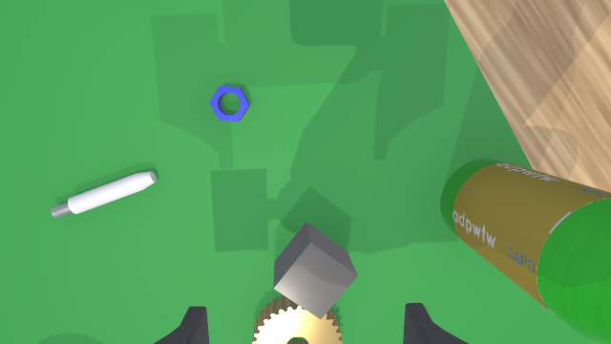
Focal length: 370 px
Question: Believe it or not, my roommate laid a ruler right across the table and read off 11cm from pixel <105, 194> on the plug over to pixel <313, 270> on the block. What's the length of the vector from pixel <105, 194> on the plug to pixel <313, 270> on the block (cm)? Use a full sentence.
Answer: The Euclidean distance from pixel <105, 194> on the plug to pixel <313, 270> on the block measures 11cm.

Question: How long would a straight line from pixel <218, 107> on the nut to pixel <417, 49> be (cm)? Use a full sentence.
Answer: In the real scene, pixel <218, 107> on the nut and pixel <417, 49> are separated by 10.5cm, point to point.

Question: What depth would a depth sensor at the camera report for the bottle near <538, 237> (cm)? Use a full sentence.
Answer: Measured from the camera, the bottle near <538, 237> is 12.9cm away.

